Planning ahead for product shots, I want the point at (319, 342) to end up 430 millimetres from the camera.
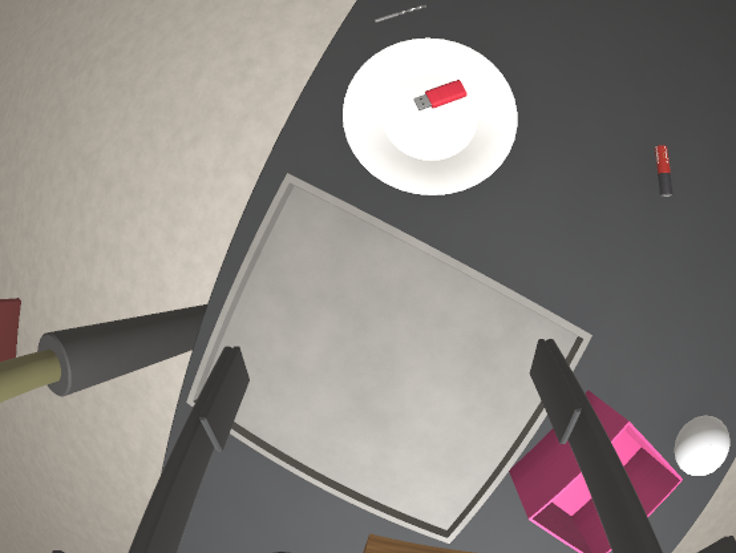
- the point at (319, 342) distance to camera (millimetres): 327
